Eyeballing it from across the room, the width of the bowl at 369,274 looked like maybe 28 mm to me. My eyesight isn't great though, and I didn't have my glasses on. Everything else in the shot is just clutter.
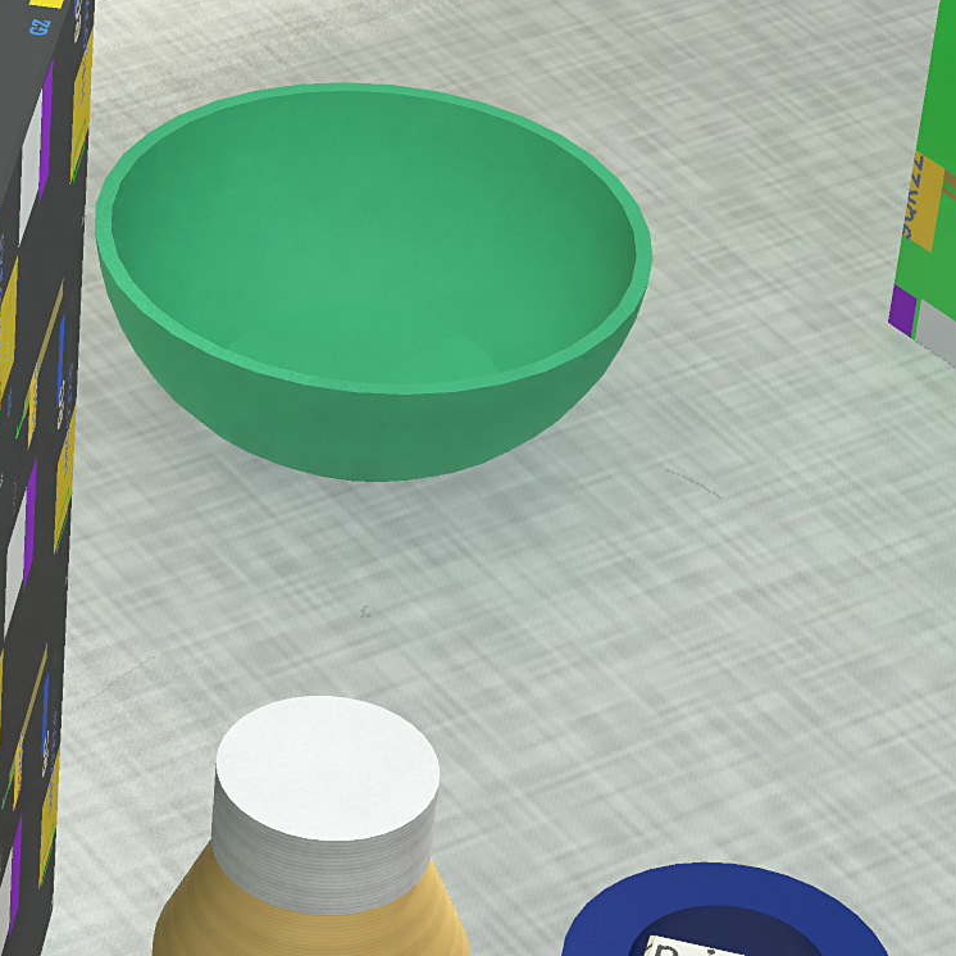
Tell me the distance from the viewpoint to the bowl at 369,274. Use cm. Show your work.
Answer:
Actual span ≈ 9.8 cm
Opposite edges: (104, 281), (647, 281)
Span in pixels = 647 - 104 = 543 px
Focal length ≈ 4820 px
Depth = focal length × actual span / span in pixels = 4820 × 9.8 / 543 = 87.0 cm
